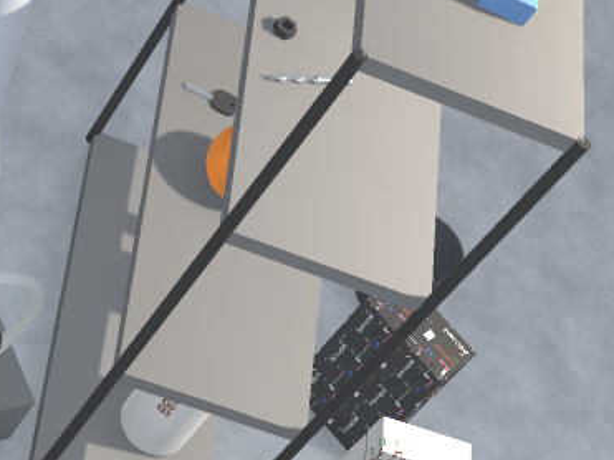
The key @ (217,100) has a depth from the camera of 1.82 metres.
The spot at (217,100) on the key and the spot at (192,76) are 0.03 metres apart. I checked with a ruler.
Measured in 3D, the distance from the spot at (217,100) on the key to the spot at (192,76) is 0.03 metres.
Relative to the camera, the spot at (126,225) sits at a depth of 1.86 metres.
